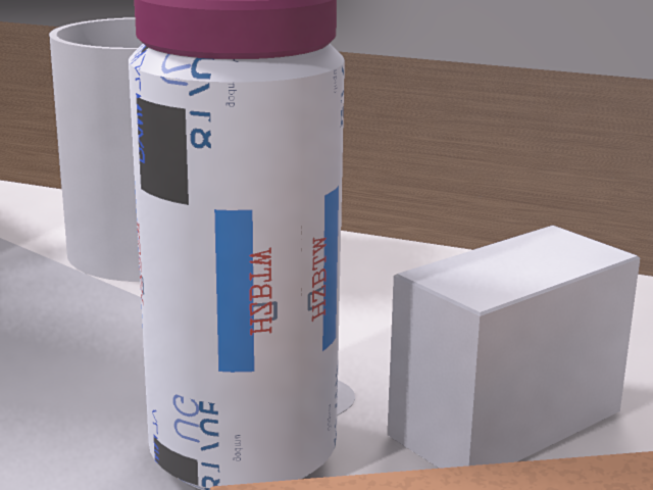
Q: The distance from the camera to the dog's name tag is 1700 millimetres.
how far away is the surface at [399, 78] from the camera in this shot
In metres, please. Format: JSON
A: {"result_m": 4.523}
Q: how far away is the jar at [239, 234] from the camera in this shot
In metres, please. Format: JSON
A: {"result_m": 0.291}
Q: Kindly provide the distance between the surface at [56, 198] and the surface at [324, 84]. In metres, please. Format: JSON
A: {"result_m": 0.335}
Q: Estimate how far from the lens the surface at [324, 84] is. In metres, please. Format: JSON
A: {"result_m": 0.289}
